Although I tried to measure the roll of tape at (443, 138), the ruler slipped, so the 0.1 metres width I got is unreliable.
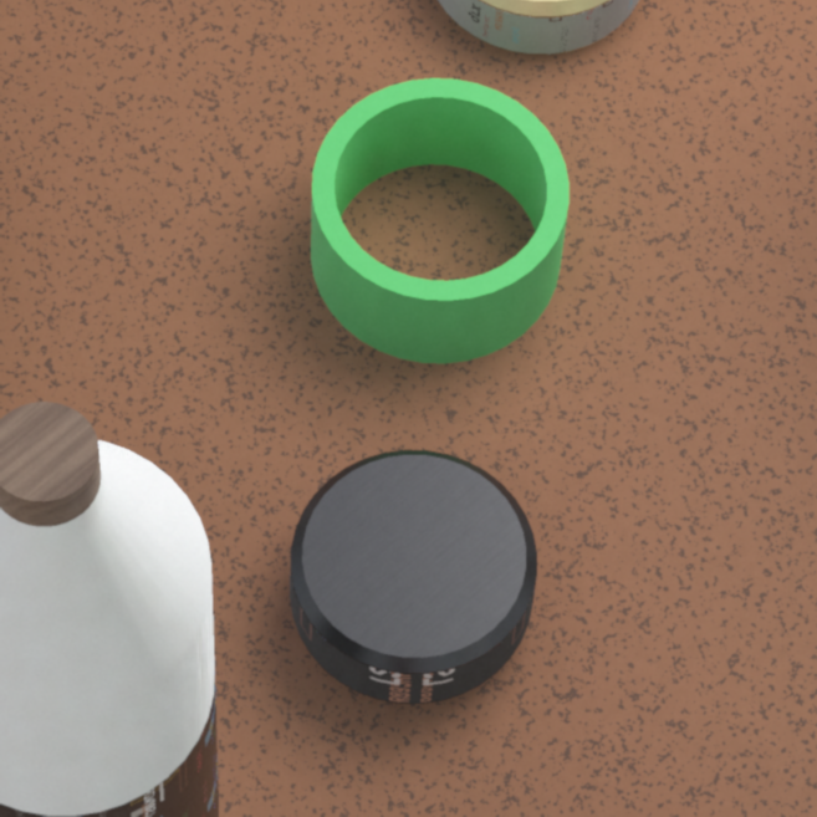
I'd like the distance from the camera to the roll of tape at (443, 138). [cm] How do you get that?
Physical size ≈ 8.9 cm
Edges: (312, 217), (565, 224)
Apparent size = √((565 − 312)² + (224 − 217)²) = 253 px
Focal length ≈ 4020 px
Distance = focal length × physical size ÷ apparent size = 4020 × 8.9 ÷ 253 = 141.4 cm
